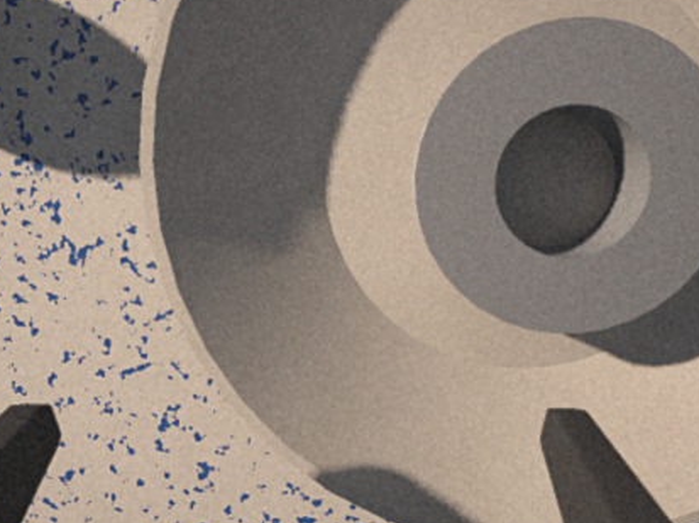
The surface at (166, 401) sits 159 millimetres from the camera.
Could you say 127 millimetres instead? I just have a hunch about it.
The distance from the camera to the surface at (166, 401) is 159 millimetres.
